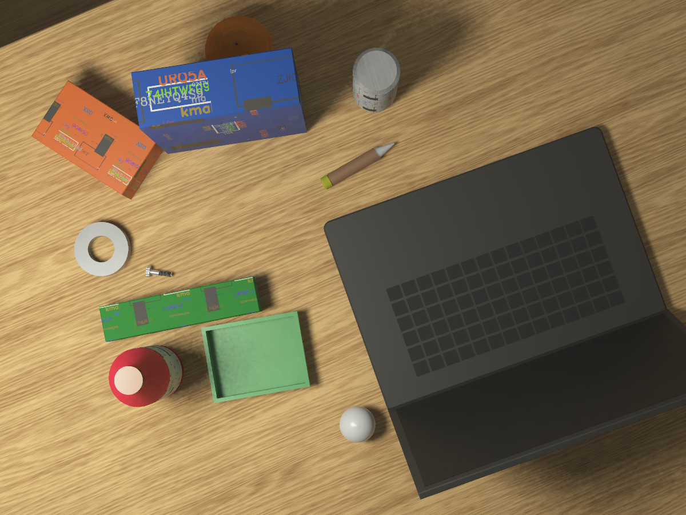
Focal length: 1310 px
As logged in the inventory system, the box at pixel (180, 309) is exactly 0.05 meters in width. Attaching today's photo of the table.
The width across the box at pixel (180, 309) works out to 0.05 meters.
